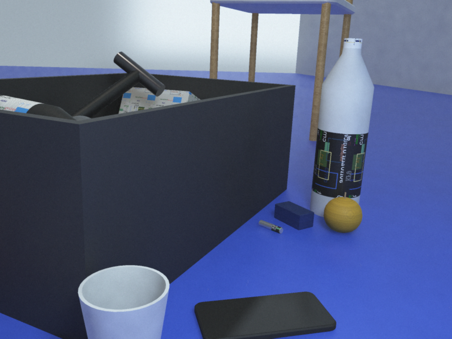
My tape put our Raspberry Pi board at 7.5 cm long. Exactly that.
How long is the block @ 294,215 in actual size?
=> 7.1 cm
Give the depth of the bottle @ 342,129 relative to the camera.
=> 75.2 cm
